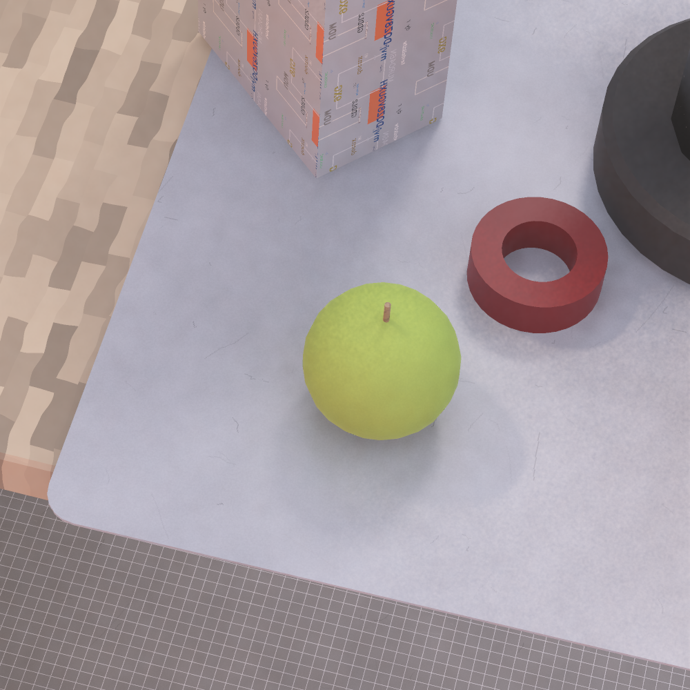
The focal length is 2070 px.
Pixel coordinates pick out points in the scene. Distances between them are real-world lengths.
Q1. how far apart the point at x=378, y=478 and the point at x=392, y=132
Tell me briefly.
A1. I get 17.4 centimetres.

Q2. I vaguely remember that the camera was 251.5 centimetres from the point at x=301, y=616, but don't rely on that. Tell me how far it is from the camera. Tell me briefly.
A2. It's about 164.6 centimetres away.

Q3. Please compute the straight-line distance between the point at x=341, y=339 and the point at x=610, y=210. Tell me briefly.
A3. It comes to 16.4 centimetres.

